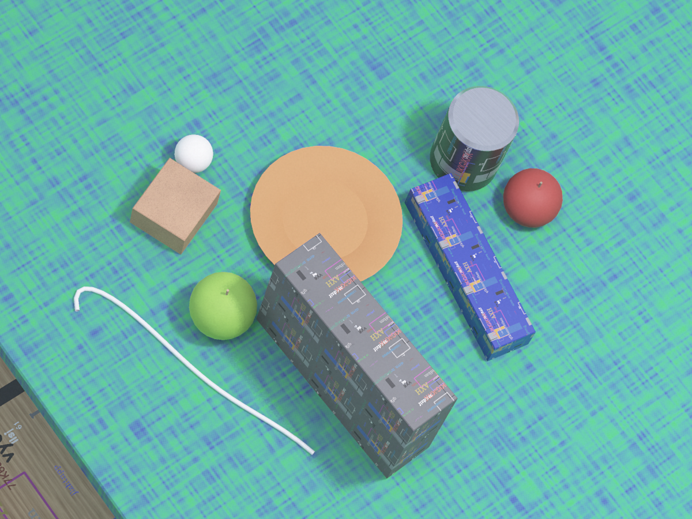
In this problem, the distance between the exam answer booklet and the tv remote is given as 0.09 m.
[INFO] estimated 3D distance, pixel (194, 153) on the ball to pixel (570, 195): 0.41 m.
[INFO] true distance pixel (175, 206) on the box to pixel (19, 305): 0.19 m.
